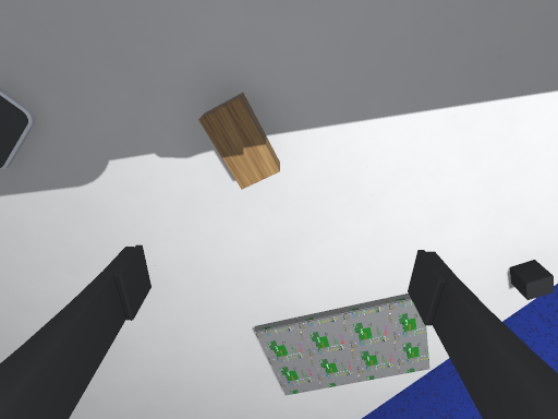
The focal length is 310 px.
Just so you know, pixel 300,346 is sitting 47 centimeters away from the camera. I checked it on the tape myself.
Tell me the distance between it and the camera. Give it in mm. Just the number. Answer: 470
